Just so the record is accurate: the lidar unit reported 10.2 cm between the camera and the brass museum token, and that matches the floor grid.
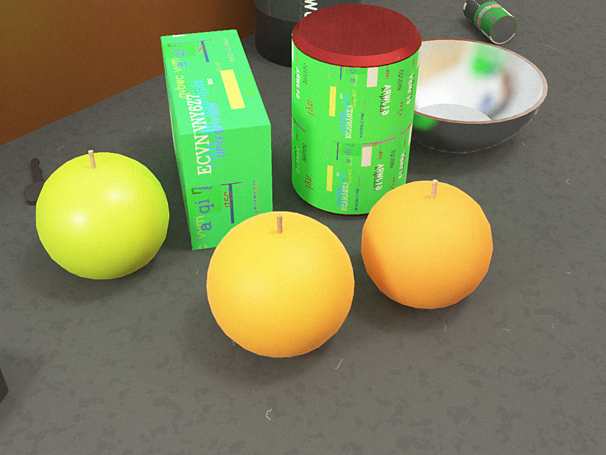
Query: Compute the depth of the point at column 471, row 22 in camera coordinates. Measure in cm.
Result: 68.7
